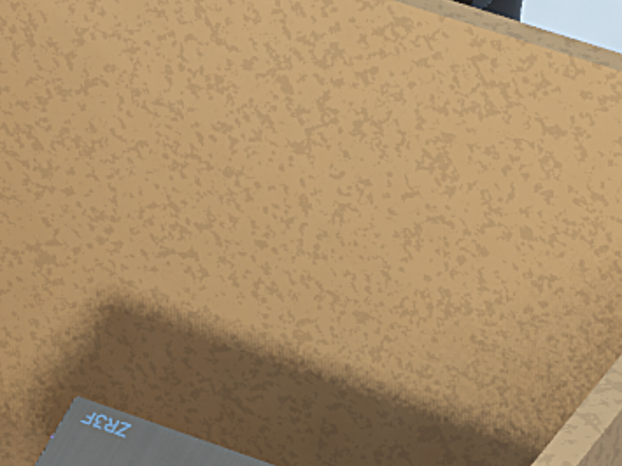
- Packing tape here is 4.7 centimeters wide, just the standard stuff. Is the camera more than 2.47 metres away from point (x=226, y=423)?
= nope
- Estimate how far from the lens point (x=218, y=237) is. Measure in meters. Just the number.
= 1.62
